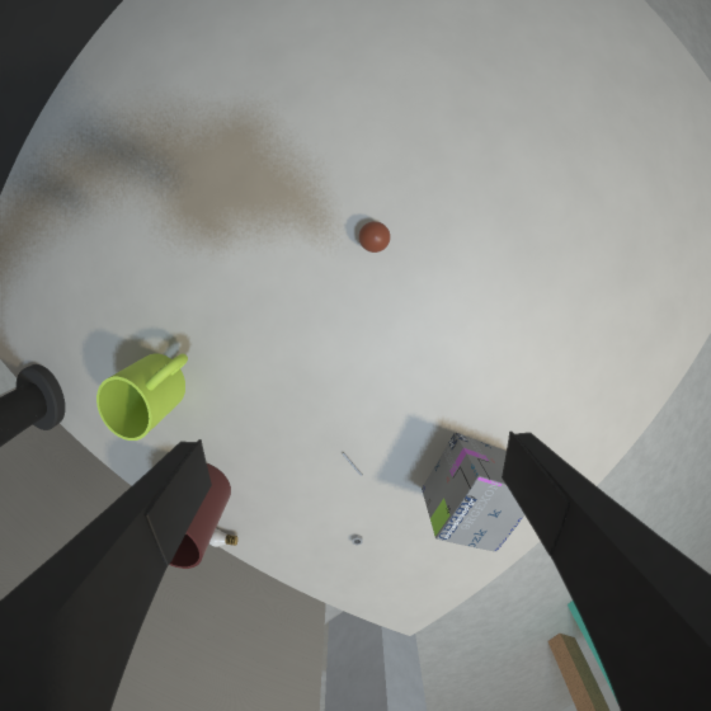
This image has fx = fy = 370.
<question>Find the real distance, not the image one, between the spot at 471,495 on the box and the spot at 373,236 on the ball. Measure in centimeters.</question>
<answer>24.8</answer>
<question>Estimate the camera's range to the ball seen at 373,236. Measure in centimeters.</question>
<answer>30.8</answer>
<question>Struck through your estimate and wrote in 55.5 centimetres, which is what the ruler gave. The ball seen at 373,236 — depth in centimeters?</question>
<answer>55.5</answer>
